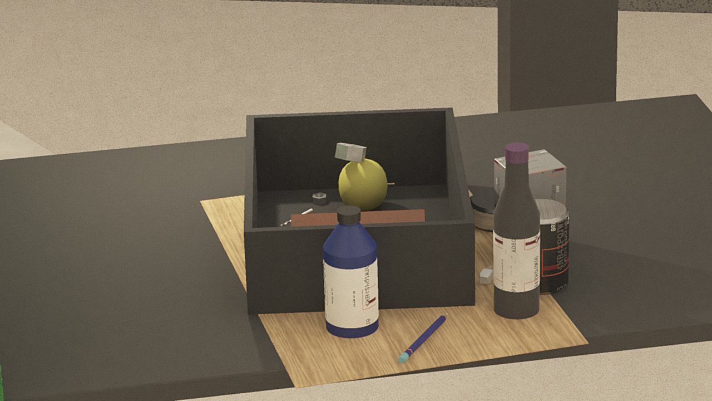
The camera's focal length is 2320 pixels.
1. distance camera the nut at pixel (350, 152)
328 centimetres
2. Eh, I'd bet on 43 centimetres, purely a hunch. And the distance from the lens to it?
328 centimetres
